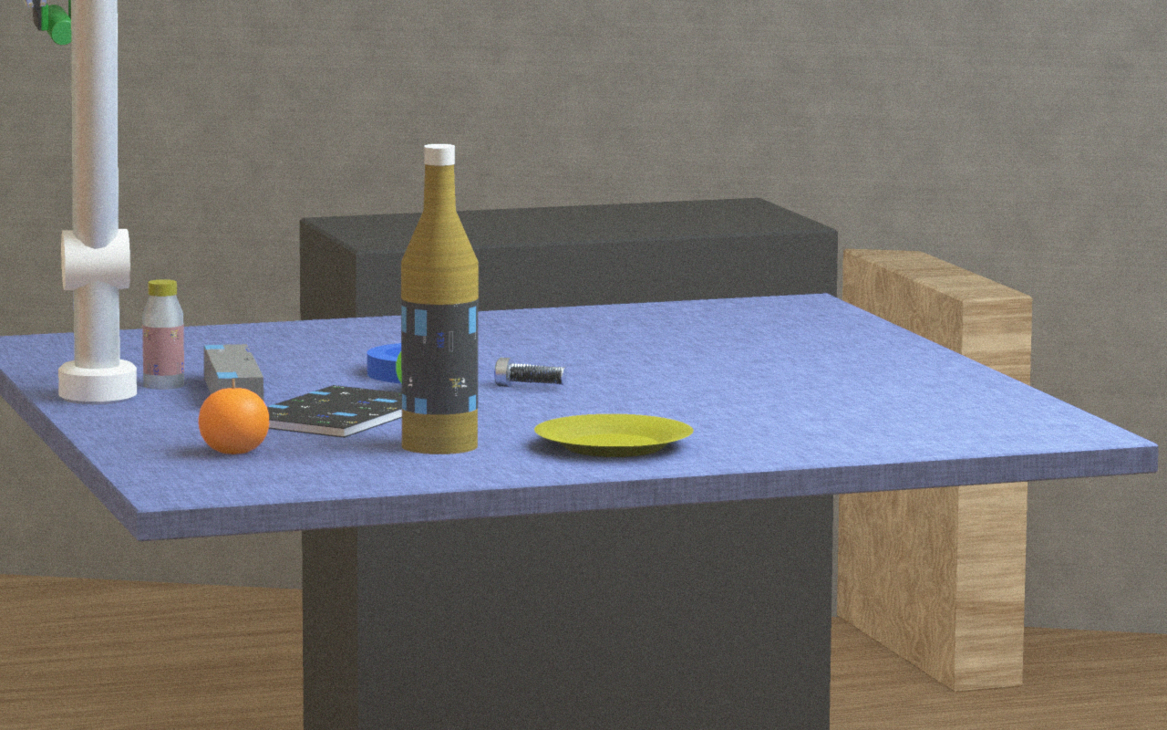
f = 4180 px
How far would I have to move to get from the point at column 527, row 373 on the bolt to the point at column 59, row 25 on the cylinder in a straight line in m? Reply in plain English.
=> Estimated: 0.78 m.
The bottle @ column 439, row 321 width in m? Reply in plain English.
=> Around 0.07 m, I'd say.
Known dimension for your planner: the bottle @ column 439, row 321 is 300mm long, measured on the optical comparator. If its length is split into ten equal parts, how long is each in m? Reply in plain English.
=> It works out to 0.03 m.
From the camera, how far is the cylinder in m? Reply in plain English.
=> Depth: 4.75 m.
